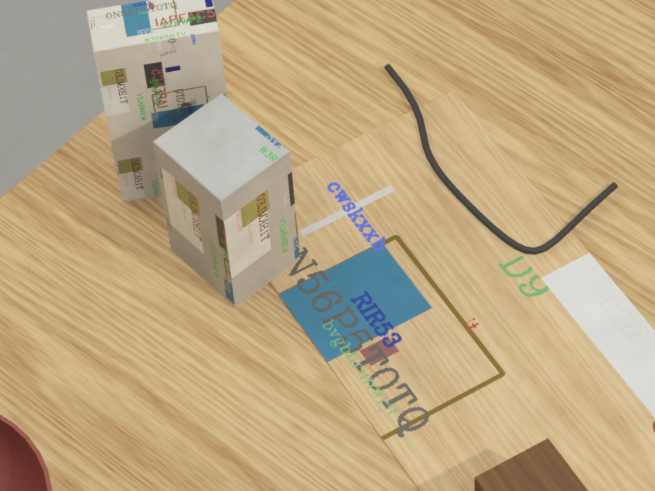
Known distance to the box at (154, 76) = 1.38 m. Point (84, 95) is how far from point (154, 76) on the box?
1.24 m
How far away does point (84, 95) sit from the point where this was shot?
2.61 m
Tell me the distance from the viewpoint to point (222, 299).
1.42 m
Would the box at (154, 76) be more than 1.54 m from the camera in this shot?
no
